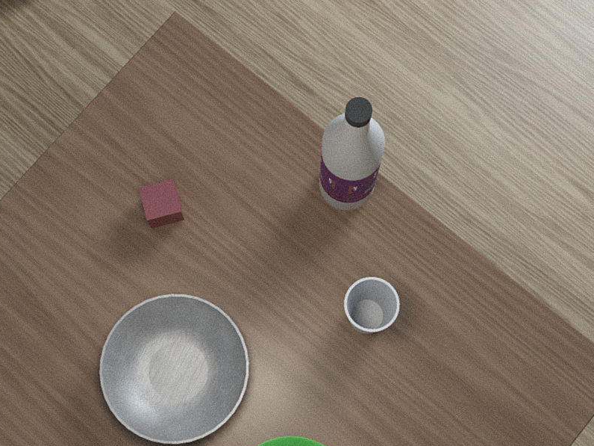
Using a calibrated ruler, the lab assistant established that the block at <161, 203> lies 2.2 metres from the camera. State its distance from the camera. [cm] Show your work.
Distance from the camera ≈ 220.0 cm, as given
No estimate is needed, so the answer is 220.0 cm.
